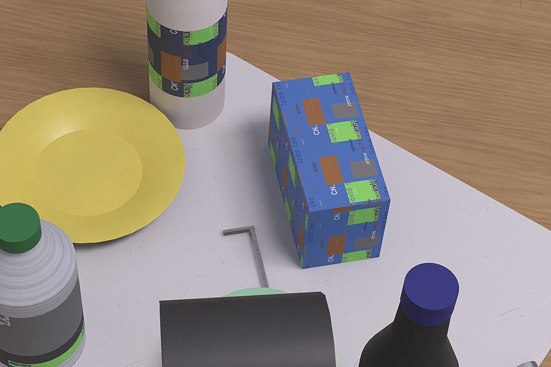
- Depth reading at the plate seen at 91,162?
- 41.8 in.
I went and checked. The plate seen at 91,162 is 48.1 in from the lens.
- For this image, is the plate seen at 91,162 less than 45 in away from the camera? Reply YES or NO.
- NO.
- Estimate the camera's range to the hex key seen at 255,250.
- 46.2 in.
